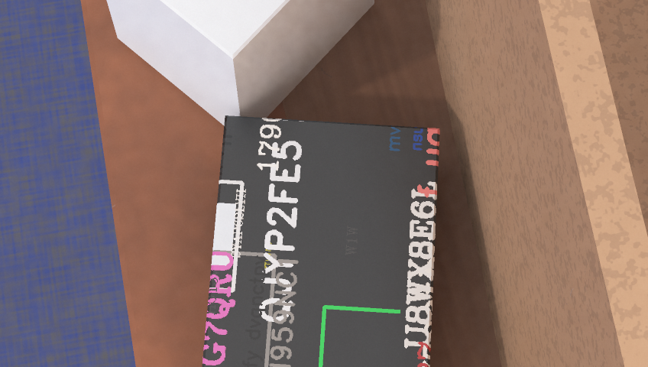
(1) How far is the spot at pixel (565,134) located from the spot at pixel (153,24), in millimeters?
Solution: 183
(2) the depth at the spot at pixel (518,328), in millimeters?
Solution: 465
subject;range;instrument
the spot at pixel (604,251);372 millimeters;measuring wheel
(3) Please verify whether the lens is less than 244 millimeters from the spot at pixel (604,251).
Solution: Nope.
